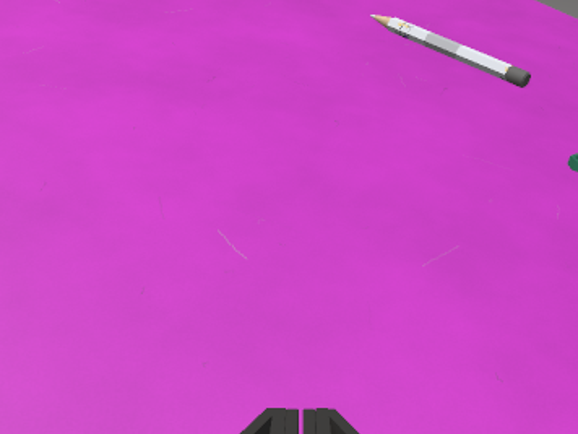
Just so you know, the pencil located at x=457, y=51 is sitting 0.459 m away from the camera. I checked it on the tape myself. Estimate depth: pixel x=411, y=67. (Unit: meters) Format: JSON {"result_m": 0.442}
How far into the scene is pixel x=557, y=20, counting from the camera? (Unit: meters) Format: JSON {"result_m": 0.585}
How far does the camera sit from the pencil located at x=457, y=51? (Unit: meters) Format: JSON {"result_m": 0.459}
